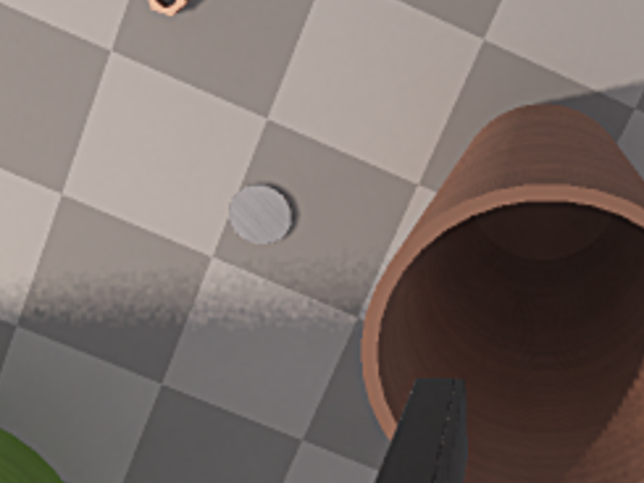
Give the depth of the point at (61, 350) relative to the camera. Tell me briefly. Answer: 33.4 centimetres from the camera.
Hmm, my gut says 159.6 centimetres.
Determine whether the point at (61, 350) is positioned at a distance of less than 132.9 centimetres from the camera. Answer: Yep.
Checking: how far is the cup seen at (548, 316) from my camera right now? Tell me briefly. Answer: Approximately 26 centimetres.
